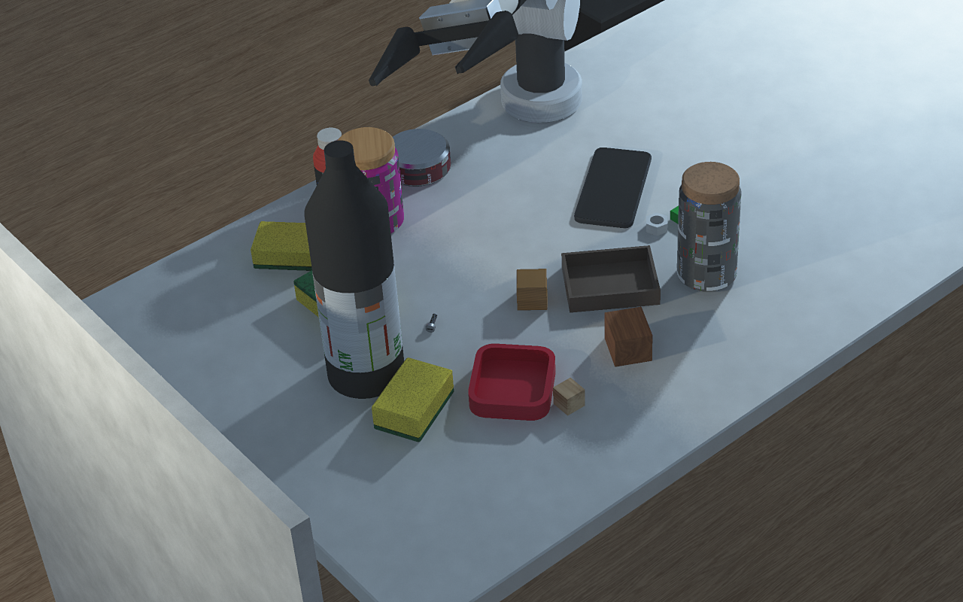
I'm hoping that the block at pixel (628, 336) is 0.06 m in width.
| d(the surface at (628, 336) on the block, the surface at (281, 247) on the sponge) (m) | 0.45 |
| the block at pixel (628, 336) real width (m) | 0.05 |
